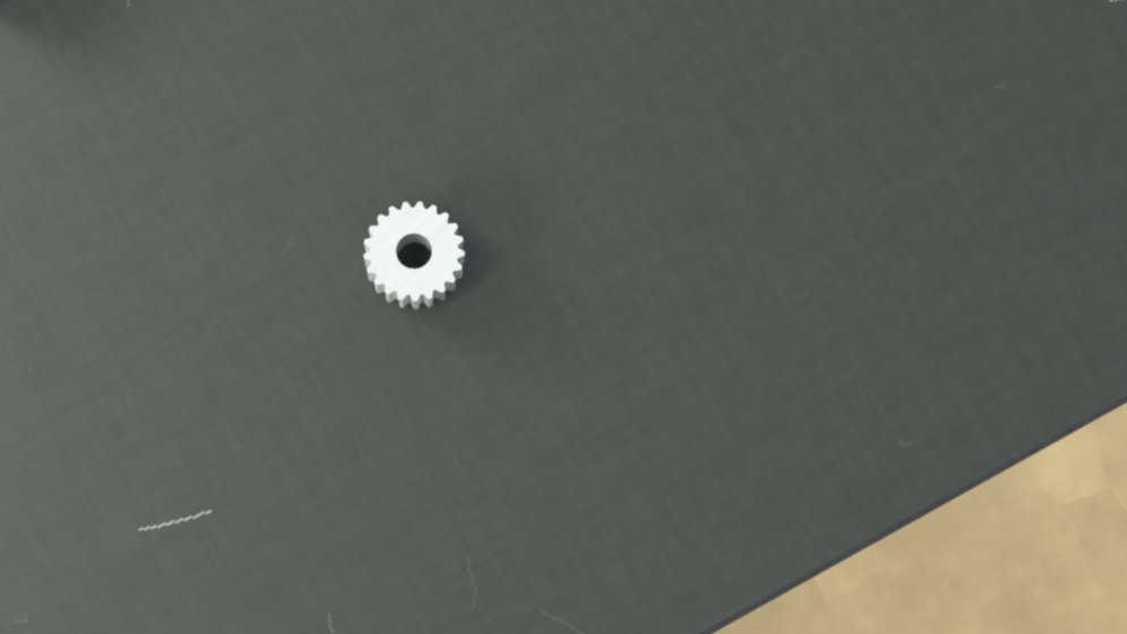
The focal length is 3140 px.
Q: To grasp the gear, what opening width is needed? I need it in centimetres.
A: 3 centimeters.
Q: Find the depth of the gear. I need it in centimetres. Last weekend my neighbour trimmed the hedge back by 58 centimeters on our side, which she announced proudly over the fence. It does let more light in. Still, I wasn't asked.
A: 96.9 centimeters.
